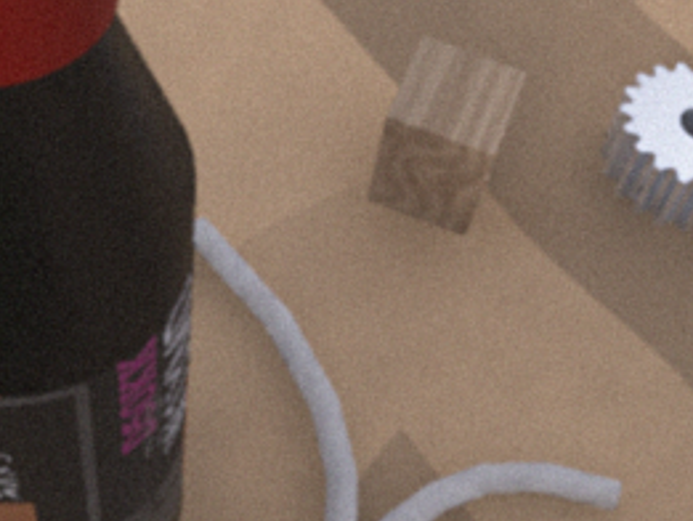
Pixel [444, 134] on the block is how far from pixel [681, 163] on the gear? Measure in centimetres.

6.3 centimetres

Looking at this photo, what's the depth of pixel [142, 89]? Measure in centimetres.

13.9 centimetres

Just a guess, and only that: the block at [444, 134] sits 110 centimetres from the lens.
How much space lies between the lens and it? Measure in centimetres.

26 centimetres

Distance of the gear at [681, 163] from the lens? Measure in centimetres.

28.2 centimetres

